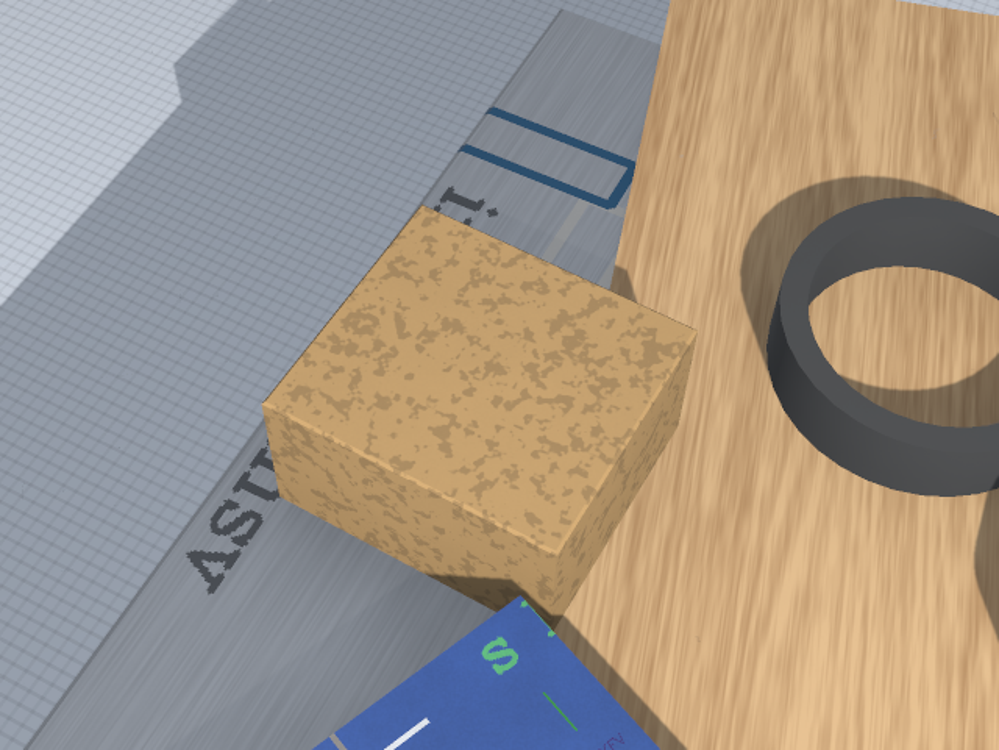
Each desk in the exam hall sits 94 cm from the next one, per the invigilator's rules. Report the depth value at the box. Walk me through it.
Actual size ≈ 9.8 cm
Endpoints: (324, 326), (637, 493)
Size in pixels = √((637 − 324)² + (493 − 326)²) = 355 px
Focal length ≈ 1540 px
Distance from the camera = focal length × actual size / size in pixels = 1540 × 9.8 / 355 = 42.5 cm
